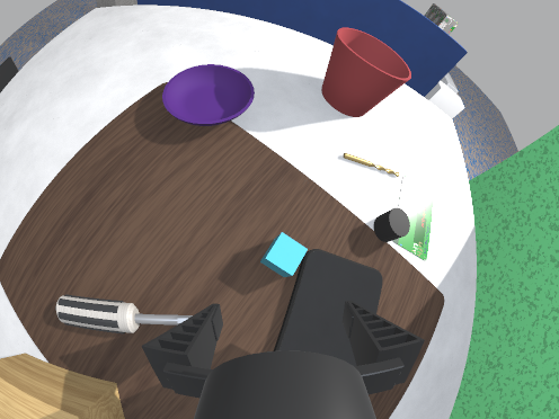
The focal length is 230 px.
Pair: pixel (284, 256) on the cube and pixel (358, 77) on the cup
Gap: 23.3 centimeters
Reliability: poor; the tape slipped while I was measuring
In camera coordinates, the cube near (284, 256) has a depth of 14.5 centimeters.
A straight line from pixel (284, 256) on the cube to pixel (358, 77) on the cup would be 17.6 centimeters long.
